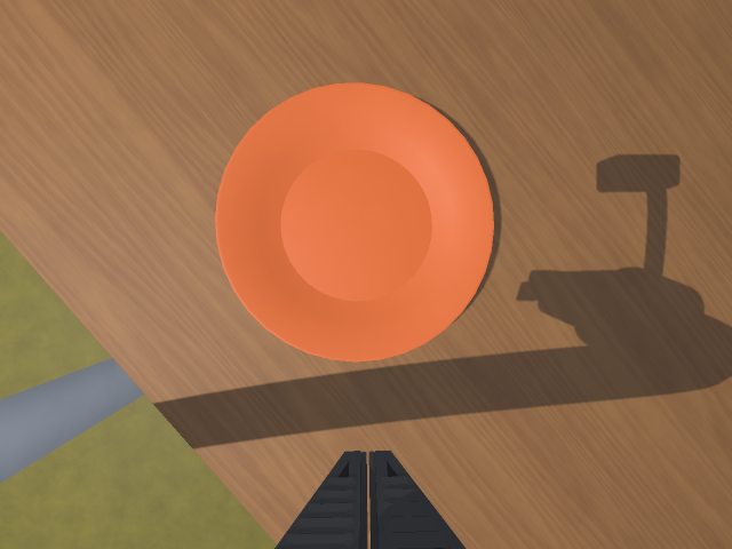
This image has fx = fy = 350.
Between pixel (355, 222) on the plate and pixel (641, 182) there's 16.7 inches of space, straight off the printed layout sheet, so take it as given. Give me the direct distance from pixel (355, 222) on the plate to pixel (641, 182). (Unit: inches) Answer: 16.7
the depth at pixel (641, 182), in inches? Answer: 20.1
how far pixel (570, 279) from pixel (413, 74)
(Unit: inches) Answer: 14.4
